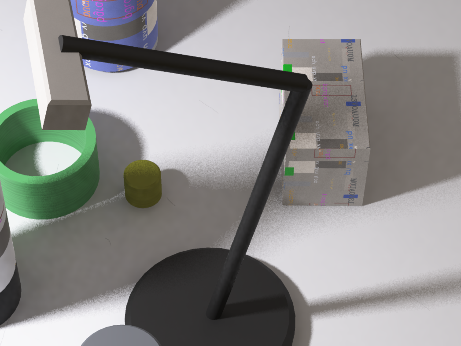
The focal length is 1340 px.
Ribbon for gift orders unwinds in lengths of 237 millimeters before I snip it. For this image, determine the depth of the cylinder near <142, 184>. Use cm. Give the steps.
True span ≈ 3.0 cm
Edges: (124, 184), (161, 182)
Span in pixels = sqrt((161 - 124)^2 + (184 - 182)^2) = 37 px
Distance from the camera = focal length * true span / span in pixels = 1340 * 3.0 / 37 = 108.6 cm
